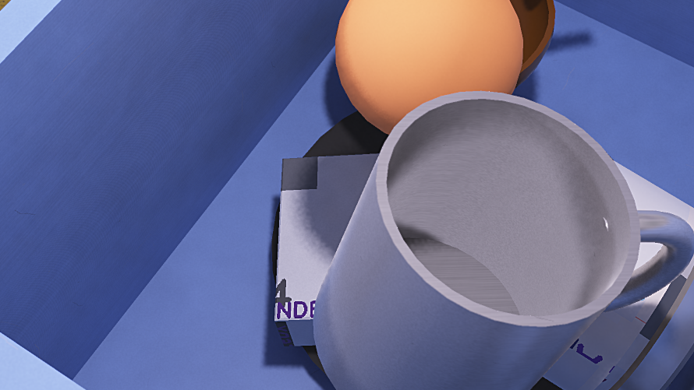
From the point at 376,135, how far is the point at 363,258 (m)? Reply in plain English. A string stretched from the point at 376,135 to the point at 363,258 would measure 0.246 metres.
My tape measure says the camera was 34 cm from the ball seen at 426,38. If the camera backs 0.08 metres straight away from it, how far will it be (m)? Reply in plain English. It works out to 0.42 metres.
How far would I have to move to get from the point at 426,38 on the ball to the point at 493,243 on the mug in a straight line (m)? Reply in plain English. A straight line from the point at 426,38 on the ball to the point at 493,243 on the mug would be 0.075 metres long.
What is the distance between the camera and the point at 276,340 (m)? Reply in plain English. The distance from the camera to the point at 276,340 is 0.492 metres.
